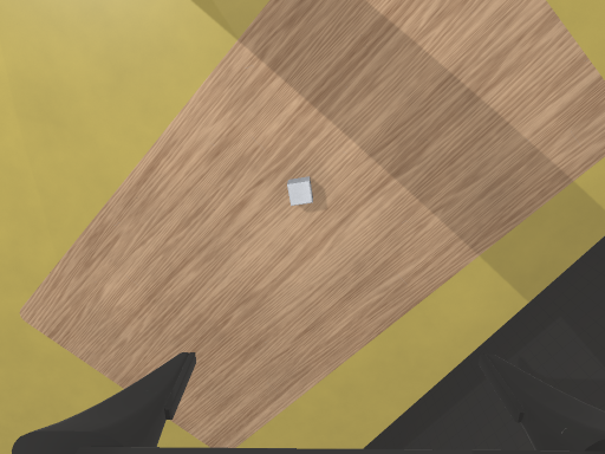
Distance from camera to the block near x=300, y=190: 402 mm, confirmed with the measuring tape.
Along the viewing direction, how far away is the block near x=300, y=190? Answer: 402 mm.
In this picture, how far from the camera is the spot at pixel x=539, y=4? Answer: Approximately 356 mm.
